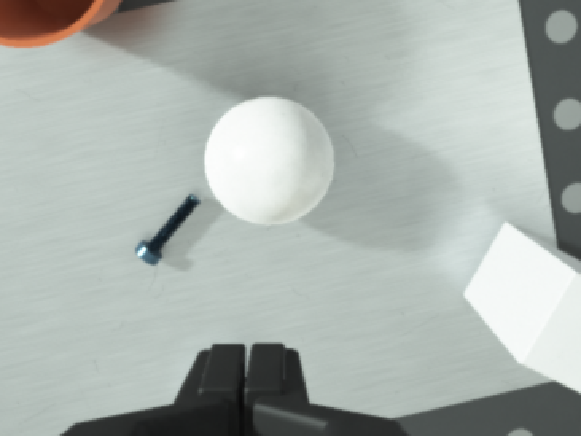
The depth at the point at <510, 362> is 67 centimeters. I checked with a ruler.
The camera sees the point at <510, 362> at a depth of 67 centimeters.
